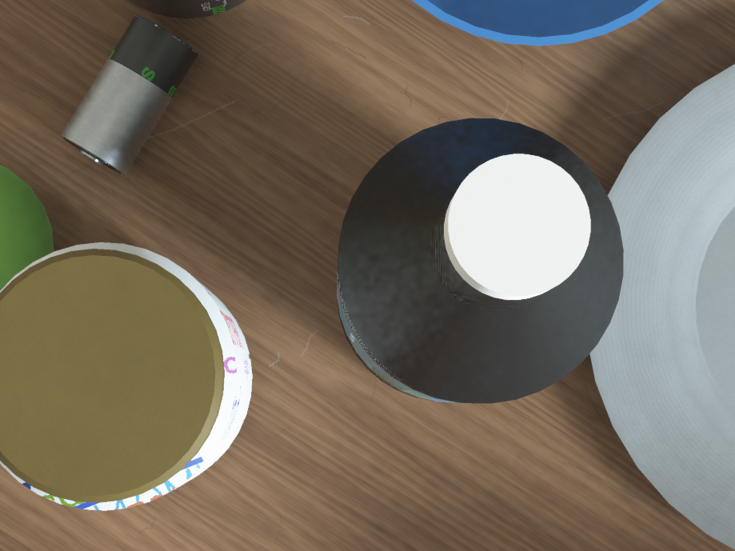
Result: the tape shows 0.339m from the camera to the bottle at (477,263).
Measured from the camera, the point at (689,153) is 0.567m away.
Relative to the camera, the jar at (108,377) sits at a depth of 0.461m.
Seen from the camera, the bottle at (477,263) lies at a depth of 0.339m.
